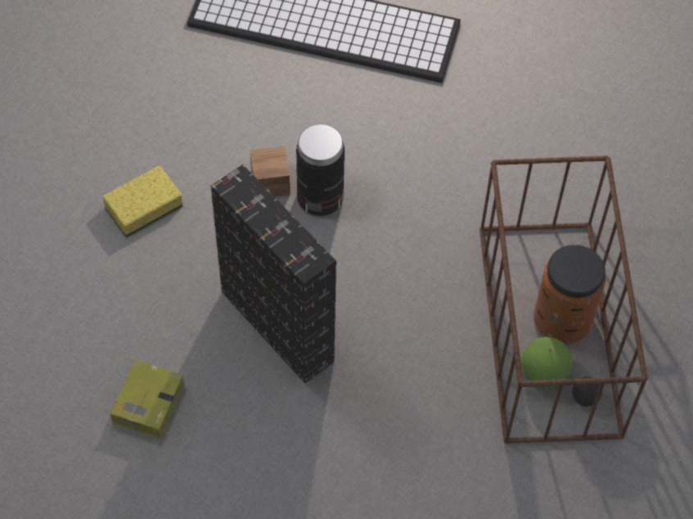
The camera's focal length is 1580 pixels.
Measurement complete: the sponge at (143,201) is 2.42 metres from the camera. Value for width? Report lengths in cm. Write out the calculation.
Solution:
Depth = 242.0 cm (from the question)
Opposite edges: (131, 180), (154, 222)
Span in pixels = sqrt((154 - 131)^2 + (222 - 180)^2) = 48 px
Actual span = depth * span in pixels / focal length = 242.0 * 48 / 1580 = 7.4 cm
